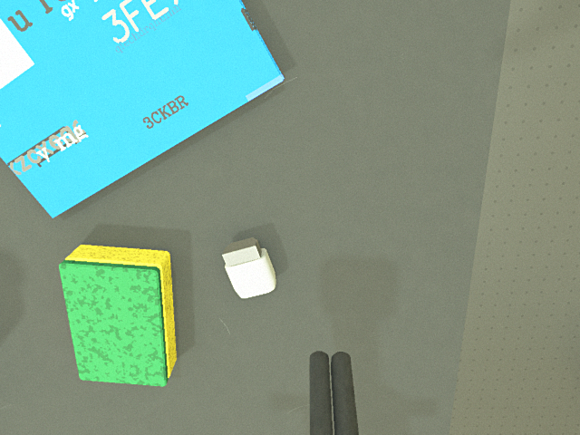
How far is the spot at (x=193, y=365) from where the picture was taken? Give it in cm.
Somewhere near 30.6 cm.
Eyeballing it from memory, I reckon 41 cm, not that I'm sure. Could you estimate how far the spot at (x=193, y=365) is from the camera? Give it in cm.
It's 30.6 cm away.
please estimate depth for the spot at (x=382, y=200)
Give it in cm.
It's 24.9 cm away.
